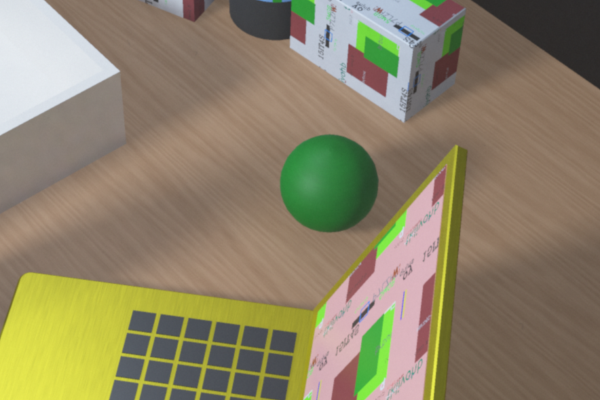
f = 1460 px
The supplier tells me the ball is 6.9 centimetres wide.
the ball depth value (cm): 101.8
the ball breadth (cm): 6.9
